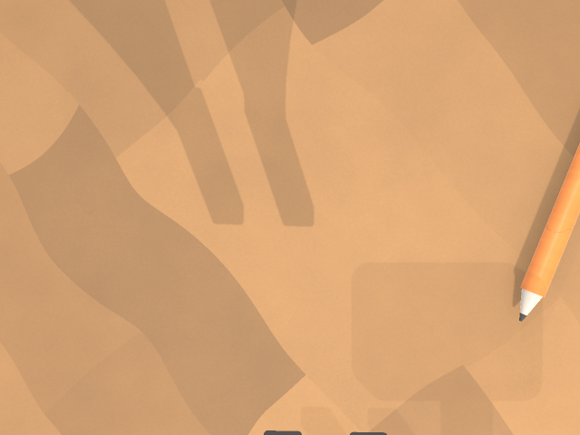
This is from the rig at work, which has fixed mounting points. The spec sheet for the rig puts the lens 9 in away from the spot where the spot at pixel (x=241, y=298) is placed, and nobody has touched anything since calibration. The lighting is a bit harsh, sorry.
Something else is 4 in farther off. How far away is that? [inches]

13 in

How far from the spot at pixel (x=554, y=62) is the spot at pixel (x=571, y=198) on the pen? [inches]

2.2 in

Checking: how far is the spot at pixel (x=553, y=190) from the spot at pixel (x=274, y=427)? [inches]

6 in

